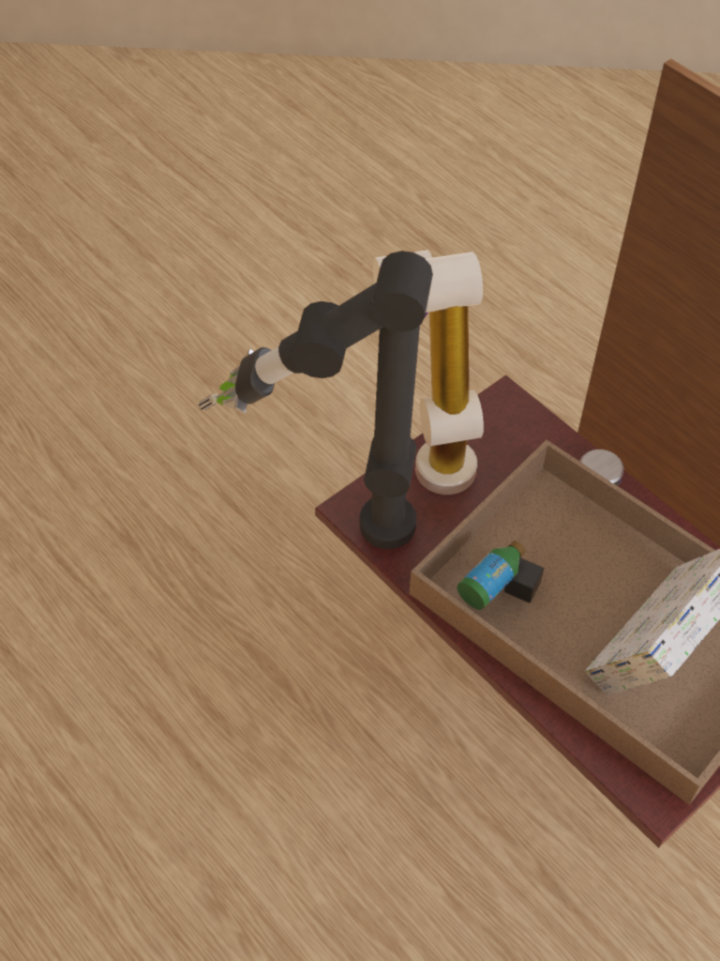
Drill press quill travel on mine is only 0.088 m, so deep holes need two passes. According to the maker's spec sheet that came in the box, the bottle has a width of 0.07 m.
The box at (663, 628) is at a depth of 2.35 m.
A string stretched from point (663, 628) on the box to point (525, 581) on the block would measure 0.34 m.
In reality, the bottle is 0.07 m wide.
